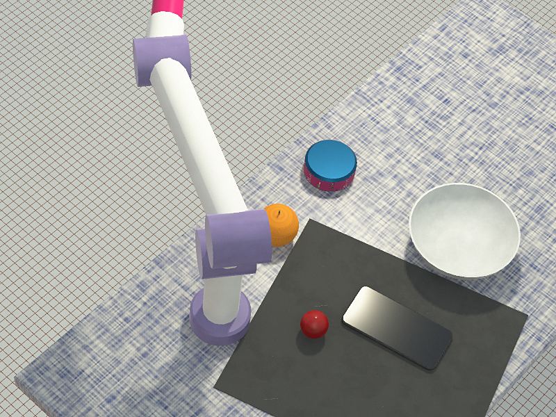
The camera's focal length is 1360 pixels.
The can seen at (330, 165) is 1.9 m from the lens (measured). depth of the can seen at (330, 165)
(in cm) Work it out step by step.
Distance from the camera ≈ 190.0 cm (given)
There's nothing to calculate: the depth is 190.0 cm.
